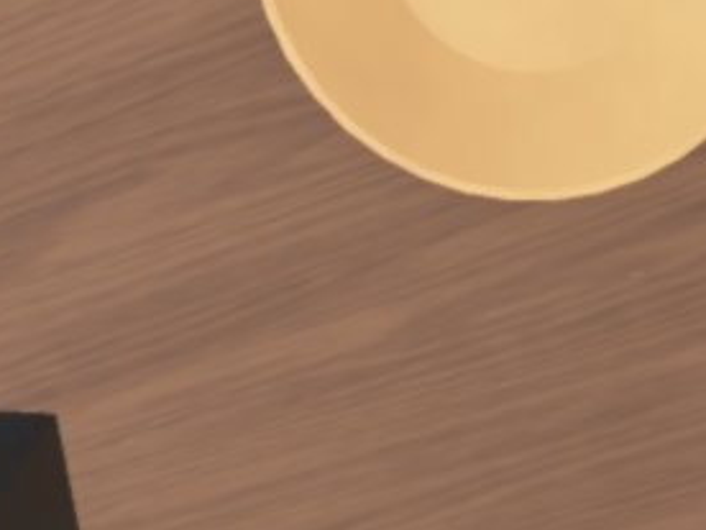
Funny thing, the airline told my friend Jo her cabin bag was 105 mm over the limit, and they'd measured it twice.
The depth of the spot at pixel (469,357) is 430 mm.
